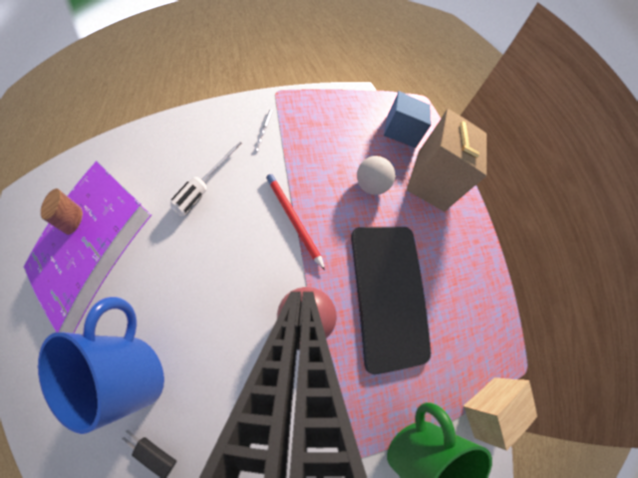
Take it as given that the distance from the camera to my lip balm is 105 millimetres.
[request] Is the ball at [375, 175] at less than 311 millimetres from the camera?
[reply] Yep.
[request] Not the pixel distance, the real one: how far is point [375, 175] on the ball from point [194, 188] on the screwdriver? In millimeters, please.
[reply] 185
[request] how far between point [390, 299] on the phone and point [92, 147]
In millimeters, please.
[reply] 463
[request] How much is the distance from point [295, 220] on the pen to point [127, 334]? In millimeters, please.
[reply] 198
